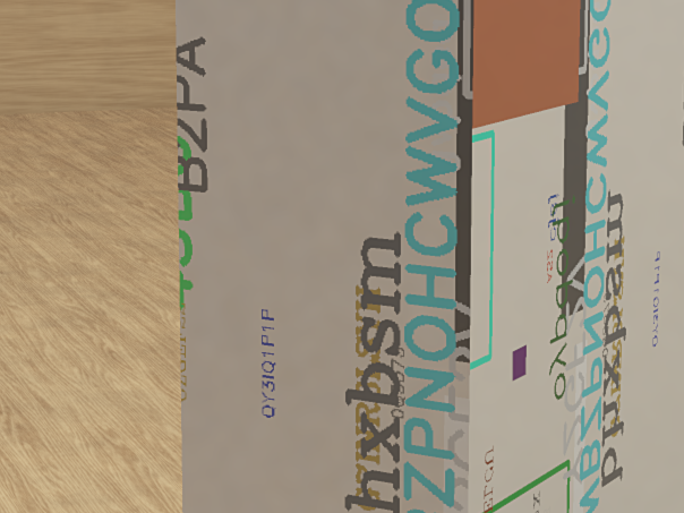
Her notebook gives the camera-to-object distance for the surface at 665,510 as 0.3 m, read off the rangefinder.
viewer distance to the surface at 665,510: 0.3 m.
